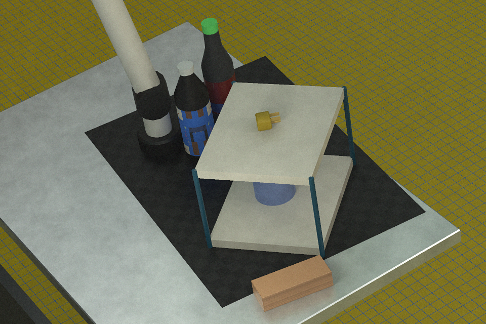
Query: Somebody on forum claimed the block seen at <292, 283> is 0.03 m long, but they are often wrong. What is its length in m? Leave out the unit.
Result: 0.13
